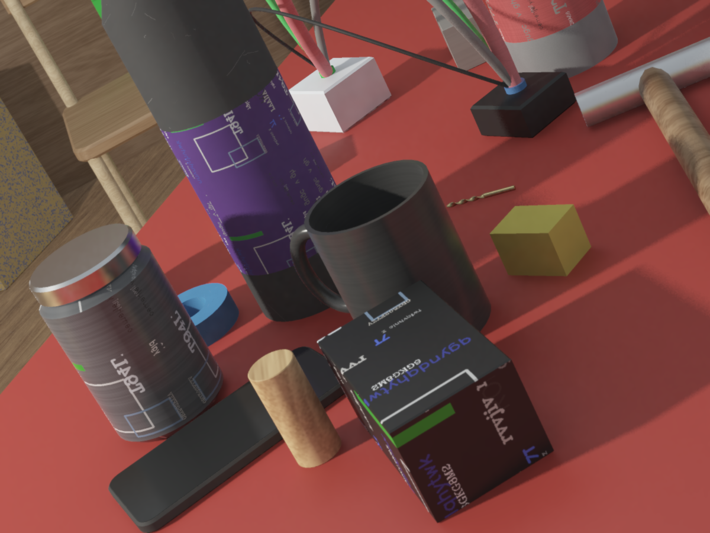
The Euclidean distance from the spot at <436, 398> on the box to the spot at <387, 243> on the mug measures 14 centimeters.
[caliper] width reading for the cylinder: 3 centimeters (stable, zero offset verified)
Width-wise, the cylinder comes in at 3 centimeters.
